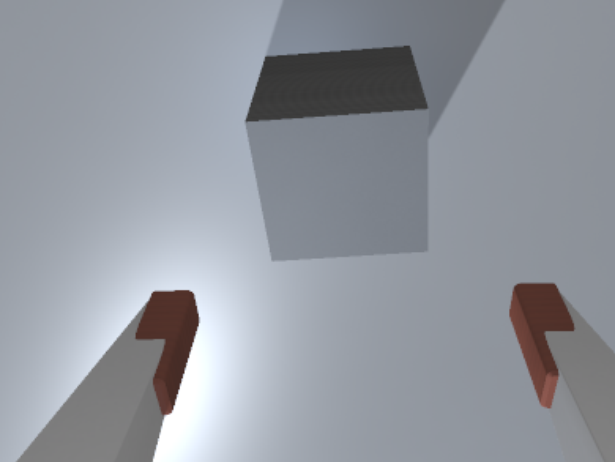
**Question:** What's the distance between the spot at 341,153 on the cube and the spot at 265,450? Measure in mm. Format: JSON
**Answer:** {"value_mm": 174}

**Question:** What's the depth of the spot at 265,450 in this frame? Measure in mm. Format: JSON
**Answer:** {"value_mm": 251}

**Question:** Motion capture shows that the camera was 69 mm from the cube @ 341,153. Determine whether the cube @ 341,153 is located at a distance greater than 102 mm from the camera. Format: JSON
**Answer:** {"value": false}

